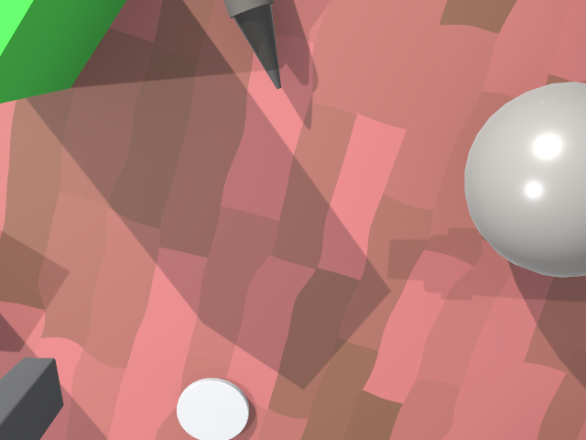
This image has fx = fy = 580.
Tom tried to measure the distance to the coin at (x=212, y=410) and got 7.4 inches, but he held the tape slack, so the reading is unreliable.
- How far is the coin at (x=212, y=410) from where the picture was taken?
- About 6.7 inches.
